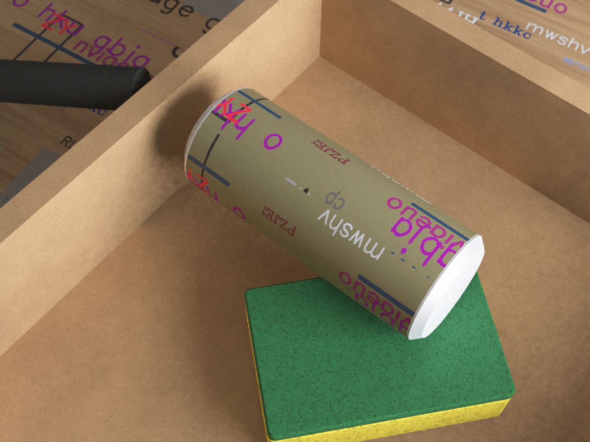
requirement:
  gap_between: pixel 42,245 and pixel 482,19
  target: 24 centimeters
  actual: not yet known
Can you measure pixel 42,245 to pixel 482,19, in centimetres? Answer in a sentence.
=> Going straight from pixel 42,245 to pixel 482,19 covers 30 centimeters.
